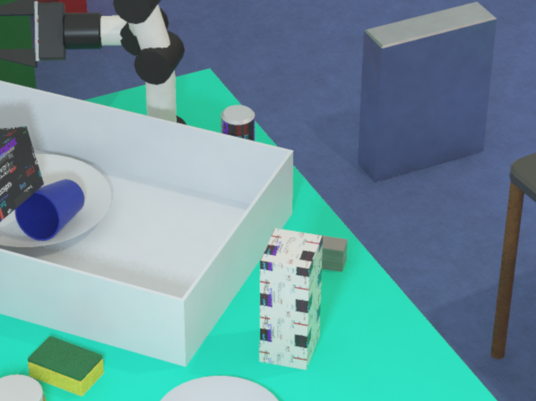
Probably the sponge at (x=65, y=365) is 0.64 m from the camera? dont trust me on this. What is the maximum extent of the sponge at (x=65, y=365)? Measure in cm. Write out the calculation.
Depth ≈ 251.6 cm
Opposite edges: (32, 353), (98, 378)
Apparent size = √((98 - 32)² + (378 - 353)²) = 71 px
Focal length ≈ 1790 px
Real size = depth · apparent size / focal length = 251.6 · 71 / 1790 = 10.0 cm
